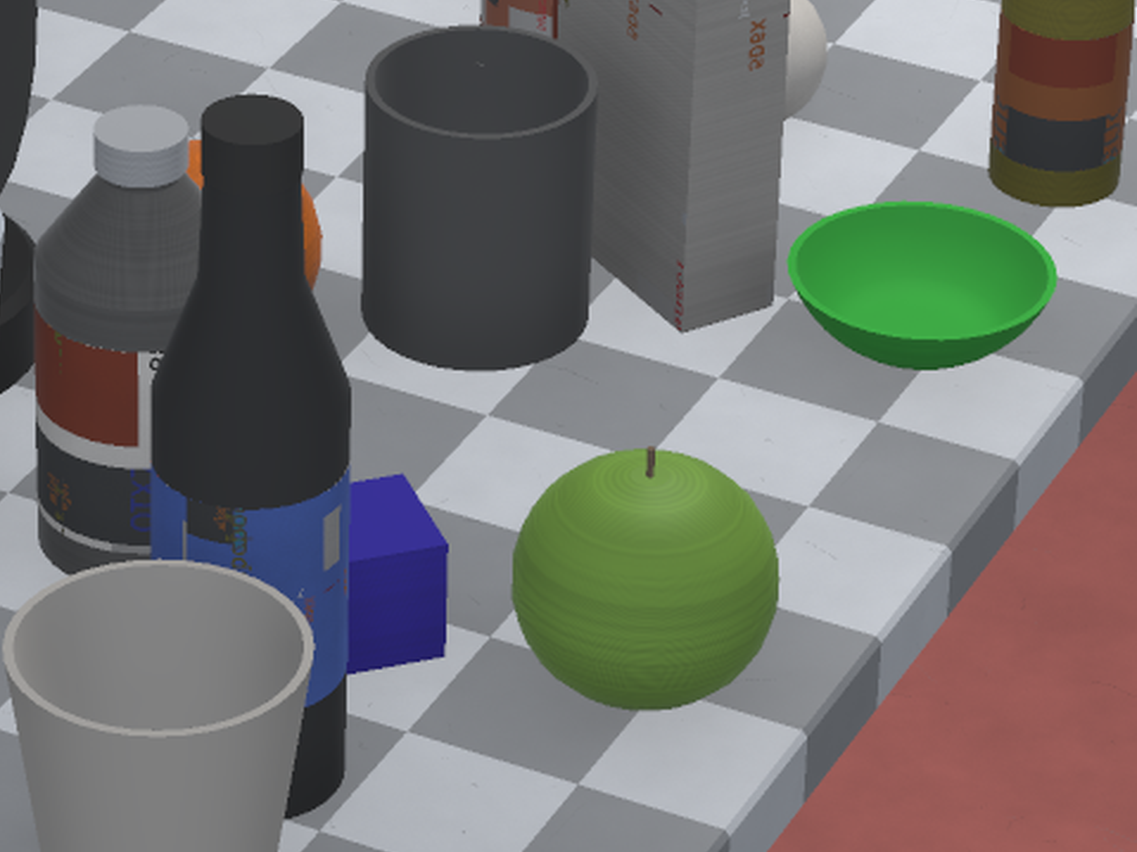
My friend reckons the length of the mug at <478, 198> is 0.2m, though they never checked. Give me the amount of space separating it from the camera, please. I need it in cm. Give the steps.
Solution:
Real size ≈ 12.0 cm
Endpoints: (470, 368), (483, 27)
Size in pixels = √((483 - 470)² + (368 - 27)²) = 341 px
Focal length ≈ 6080 px
Distance = focal length · real size / size in pixels = 6080 · 12.0 / 341 = 214.0 cm
